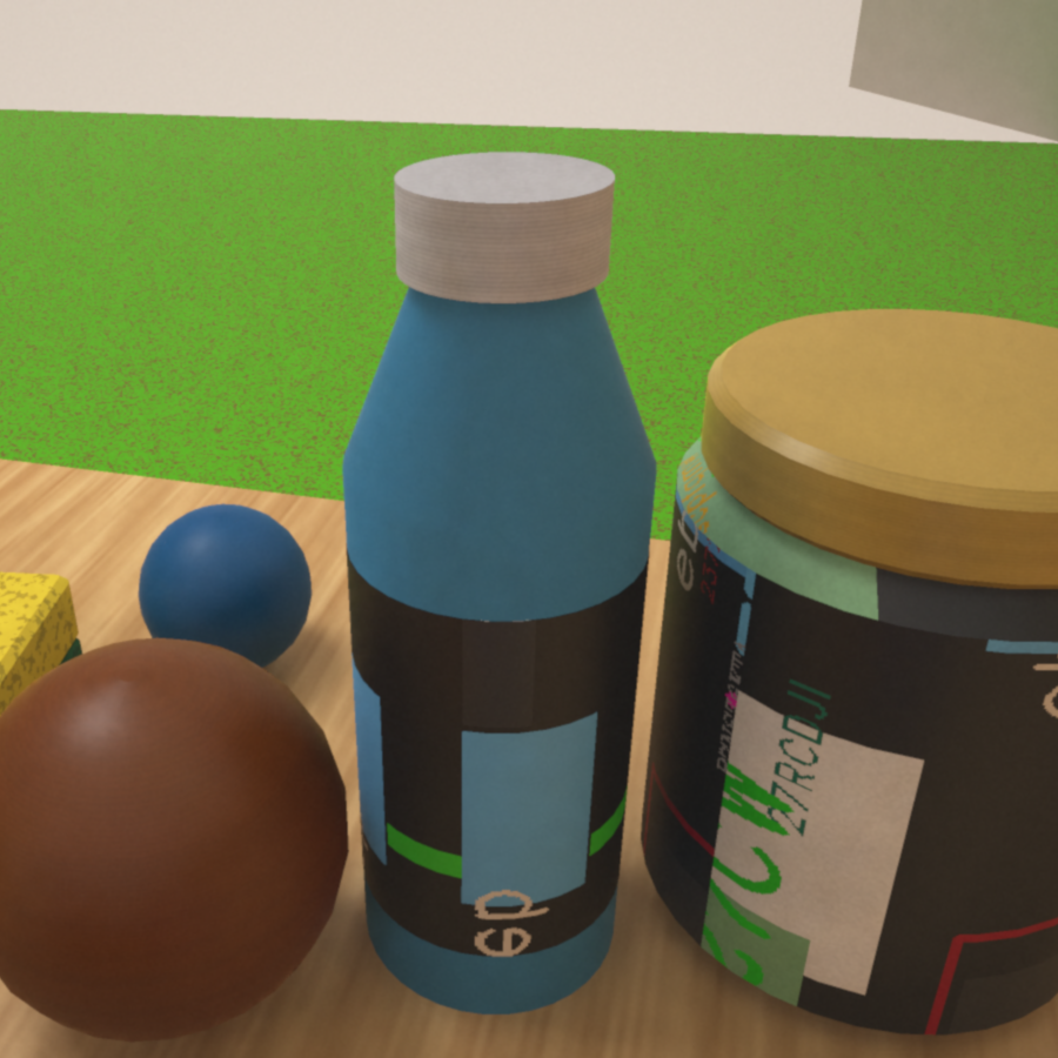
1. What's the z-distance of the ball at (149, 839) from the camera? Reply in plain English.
Measured from the camera, the ball at (149, 839) is 6.8 inches away.
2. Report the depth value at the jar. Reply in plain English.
The depth at the jar is 6.5 inches.
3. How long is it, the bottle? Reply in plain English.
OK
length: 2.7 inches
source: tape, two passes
The true length of the bottle, not its pixel size, is 2.7 inches.
